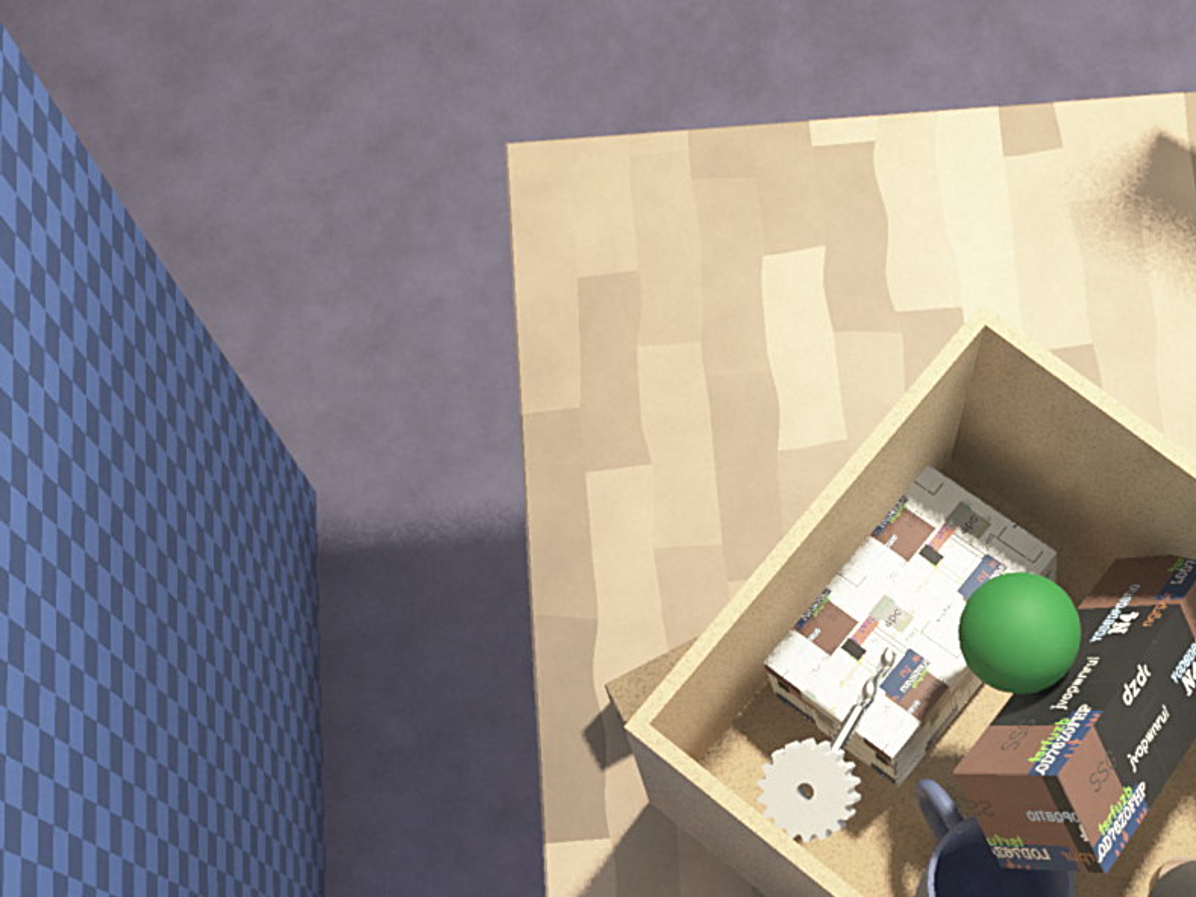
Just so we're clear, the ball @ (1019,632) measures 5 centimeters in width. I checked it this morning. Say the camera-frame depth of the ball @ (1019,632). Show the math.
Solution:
Actual span ~ 5.0 cm (from the question)
Opposite edges: (958, 632), (1080, 632)
Span in pixels = 1080 - 958 = 122 px
Focal length ~ 2030 px
Distance from the camera = focal length * actual span / span in pixels = 2030 * 5.0 / 122 = 83.2 cm
